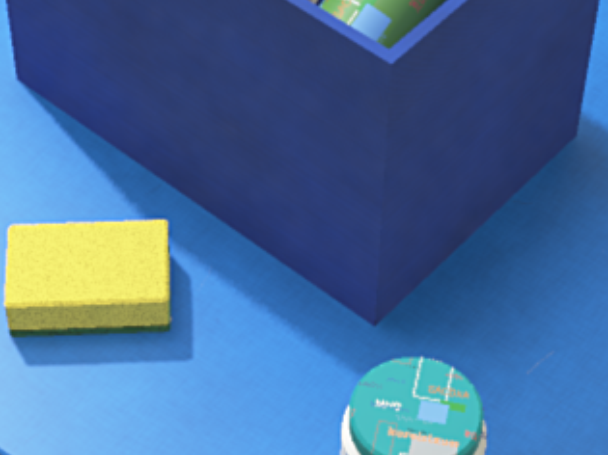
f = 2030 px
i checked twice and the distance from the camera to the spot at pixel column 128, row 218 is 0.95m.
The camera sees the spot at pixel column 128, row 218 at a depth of 0.95m.
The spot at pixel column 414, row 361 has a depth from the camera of 0.79m.
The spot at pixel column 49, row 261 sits 0.9m from the camera.
